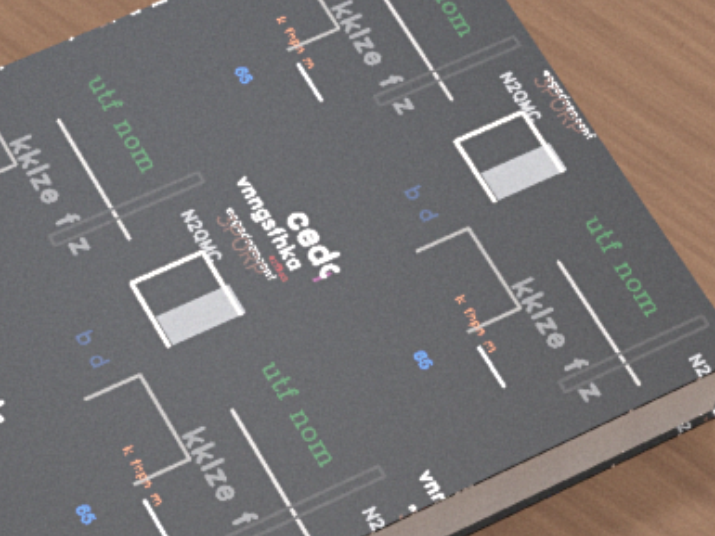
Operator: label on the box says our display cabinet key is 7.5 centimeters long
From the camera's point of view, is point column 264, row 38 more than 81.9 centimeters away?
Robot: No.
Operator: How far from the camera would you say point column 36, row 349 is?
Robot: ~66.3 centimeters.
